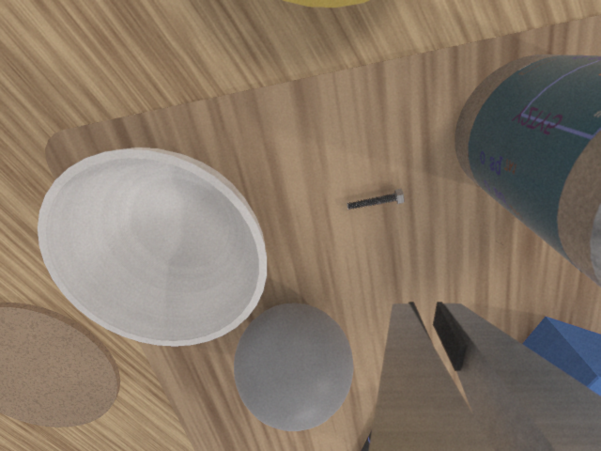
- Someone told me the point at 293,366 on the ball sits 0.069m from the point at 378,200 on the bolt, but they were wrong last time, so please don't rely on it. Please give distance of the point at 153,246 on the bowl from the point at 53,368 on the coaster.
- Roughly 0.114m.
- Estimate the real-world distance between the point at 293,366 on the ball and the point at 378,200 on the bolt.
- Roughly 0.08m.
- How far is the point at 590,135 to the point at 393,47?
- Roughly 0.081m.
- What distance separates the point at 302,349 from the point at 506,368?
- Roughly 0.096m.
